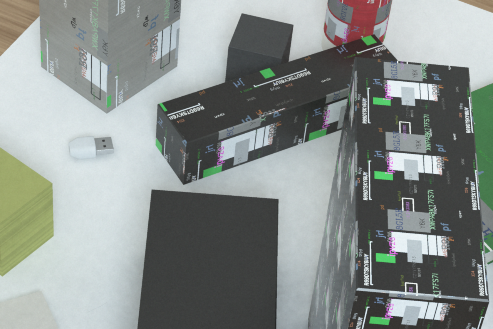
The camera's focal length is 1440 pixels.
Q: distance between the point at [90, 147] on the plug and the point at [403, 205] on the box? The Euclidean distance from the point at [90, 147] on the plug to the point at [403, 205] on the box measures 34.8cm.
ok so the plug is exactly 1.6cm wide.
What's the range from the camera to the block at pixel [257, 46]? The distance between the lens and the block at pixel [257, 46] is 104.3cm.
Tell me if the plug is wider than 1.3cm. yep
